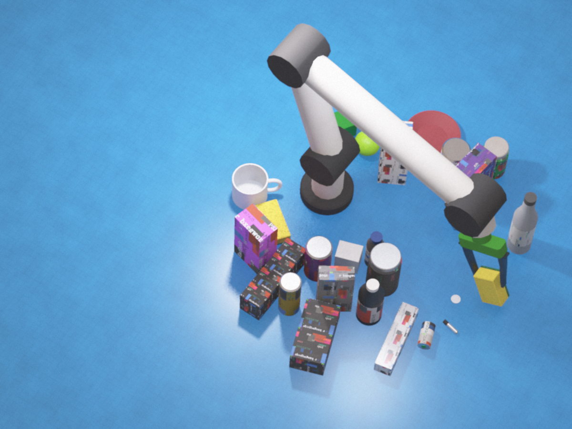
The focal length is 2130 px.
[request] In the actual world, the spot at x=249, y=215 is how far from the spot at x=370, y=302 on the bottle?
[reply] 1.2 ft
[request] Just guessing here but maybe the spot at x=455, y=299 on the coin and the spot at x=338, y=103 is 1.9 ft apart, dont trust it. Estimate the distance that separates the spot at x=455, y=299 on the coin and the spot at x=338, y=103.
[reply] Straight line: 2 ft.
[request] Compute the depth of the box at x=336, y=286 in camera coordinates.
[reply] Depth: 16.7 ft.
